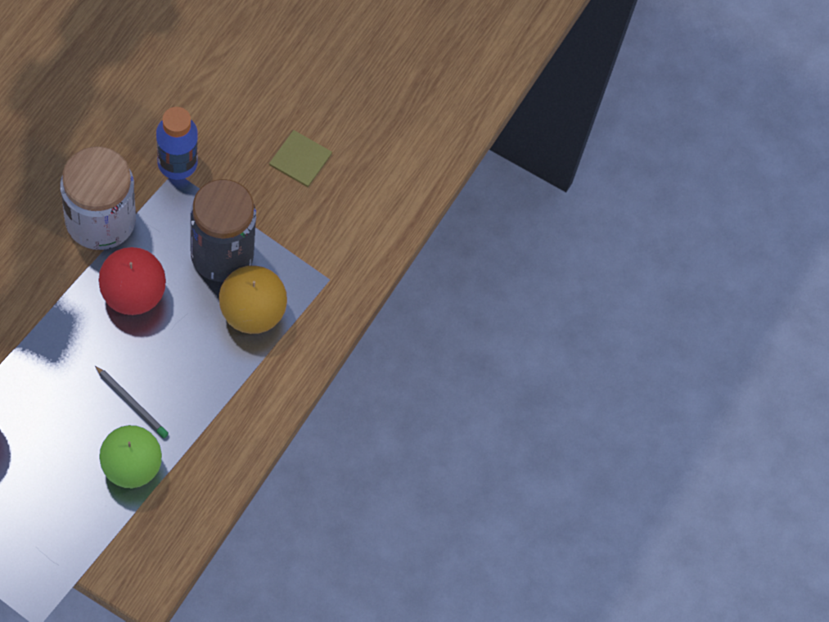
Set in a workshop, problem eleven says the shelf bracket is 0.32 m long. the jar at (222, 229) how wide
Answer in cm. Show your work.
Depth ≈ 210.5 cm
Edges: (191, 230), (254, 230)
Apparent size = 254 - 191 = 63 px
Focal length ≈ 2040 px
Actual size = depth × apparent size / focal length = 210.5 × 63 / 2040 = 6.5 cm
